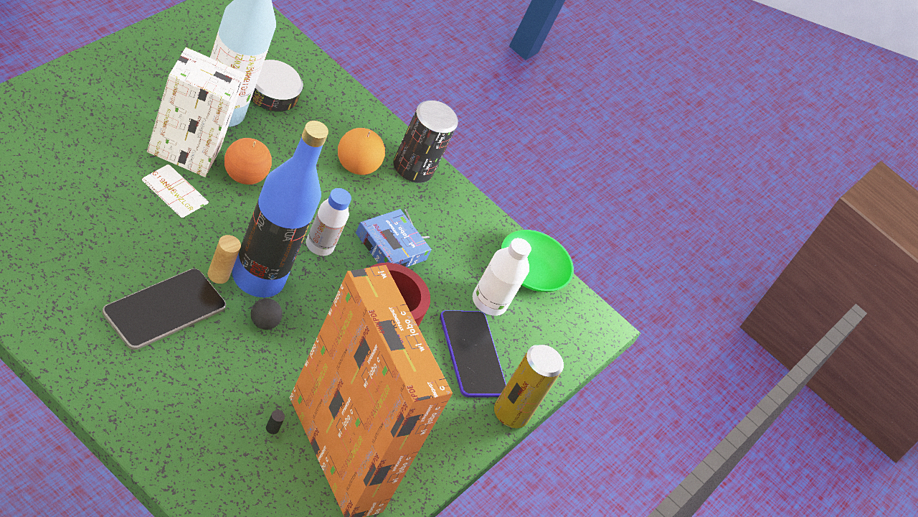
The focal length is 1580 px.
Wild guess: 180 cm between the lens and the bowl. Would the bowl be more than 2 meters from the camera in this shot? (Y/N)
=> Y.
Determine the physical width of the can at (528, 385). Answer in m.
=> 0.05 meters.
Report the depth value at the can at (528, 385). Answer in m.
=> 2.12 meters.
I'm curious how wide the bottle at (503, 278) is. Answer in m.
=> 0.05 meters.
